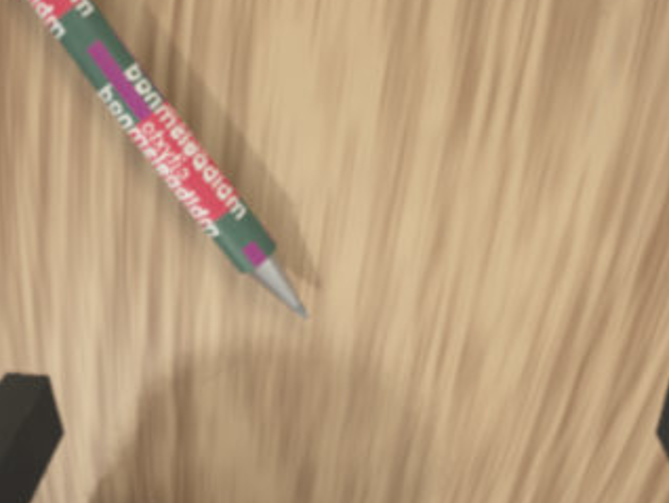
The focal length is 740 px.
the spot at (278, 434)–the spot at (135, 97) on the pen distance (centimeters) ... 9.4
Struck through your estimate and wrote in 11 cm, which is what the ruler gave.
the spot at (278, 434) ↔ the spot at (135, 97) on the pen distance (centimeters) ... 11
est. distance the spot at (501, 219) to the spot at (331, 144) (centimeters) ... 4.7
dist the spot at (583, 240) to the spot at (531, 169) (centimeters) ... 2.6
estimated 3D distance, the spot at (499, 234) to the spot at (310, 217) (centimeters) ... 4.8
